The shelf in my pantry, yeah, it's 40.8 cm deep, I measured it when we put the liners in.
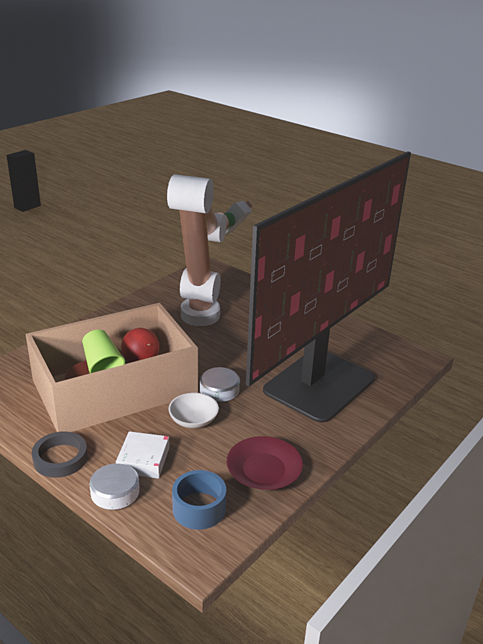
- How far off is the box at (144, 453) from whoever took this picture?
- 128.8 cm
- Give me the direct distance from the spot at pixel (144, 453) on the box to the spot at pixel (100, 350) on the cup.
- 23.7 cm
